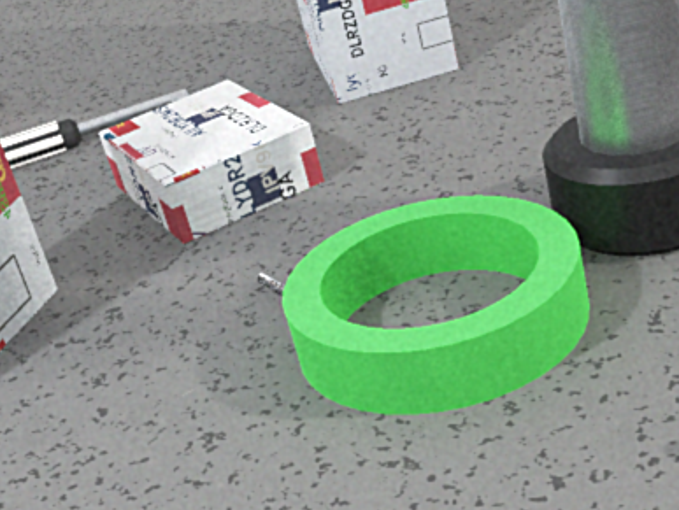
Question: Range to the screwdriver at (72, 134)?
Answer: That's 696 mm.

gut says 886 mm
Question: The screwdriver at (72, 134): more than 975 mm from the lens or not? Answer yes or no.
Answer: No.

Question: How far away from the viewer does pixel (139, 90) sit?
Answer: The camera is 764 mm from pixel (139, 90).

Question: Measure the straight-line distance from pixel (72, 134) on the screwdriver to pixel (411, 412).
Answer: Straight line: 339 mm.

